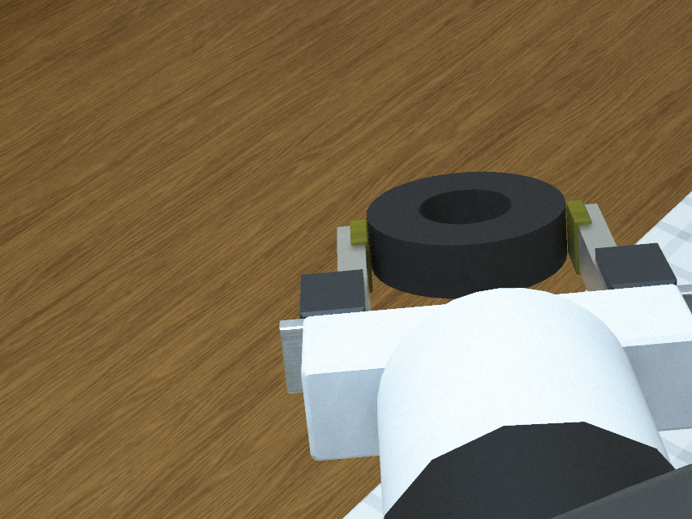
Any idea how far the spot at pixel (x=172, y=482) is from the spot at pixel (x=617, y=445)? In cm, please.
148
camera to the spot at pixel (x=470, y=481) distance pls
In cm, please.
30
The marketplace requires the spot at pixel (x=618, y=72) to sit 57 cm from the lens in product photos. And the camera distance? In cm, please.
237
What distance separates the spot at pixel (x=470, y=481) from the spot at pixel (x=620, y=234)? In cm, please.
180
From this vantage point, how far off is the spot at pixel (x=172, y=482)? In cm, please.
175
